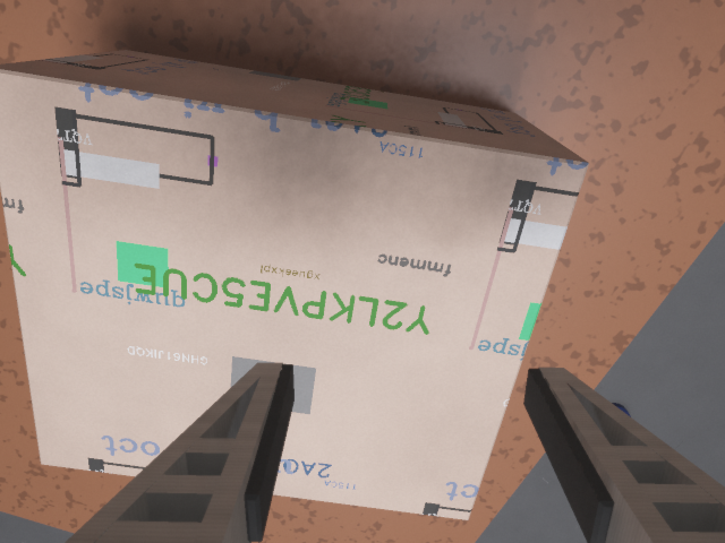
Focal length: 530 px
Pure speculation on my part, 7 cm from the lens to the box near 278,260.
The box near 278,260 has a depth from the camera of 15 cm.
